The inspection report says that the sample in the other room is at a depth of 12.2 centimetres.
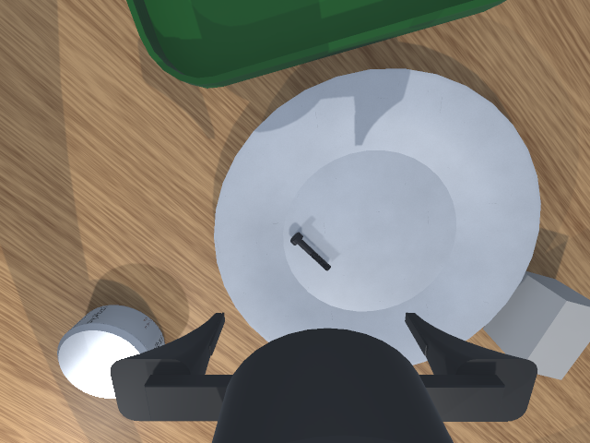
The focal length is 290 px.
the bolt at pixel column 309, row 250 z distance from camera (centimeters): 24.9
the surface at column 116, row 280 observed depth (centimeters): 27.3
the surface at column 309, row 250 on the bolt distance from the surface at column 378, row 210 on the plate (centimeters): 6.7
